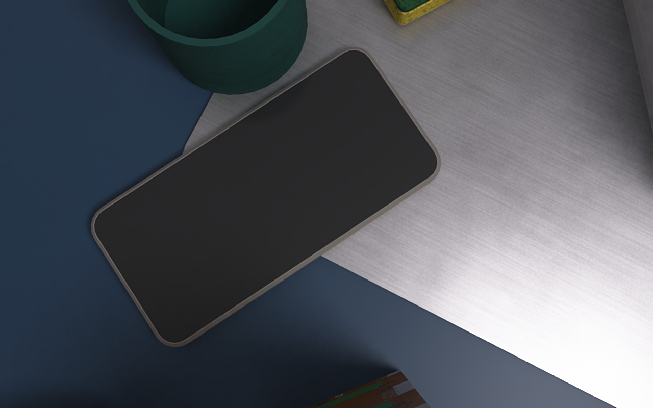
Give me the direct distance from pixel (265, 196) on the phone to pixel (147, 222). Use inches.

Around 2.2 inches

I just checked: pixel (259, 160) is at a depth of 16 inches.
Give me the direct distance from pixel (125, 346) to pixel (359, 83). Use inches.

Around 6.4 inches

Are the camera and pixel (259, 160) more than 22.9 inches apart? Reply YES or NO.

NO

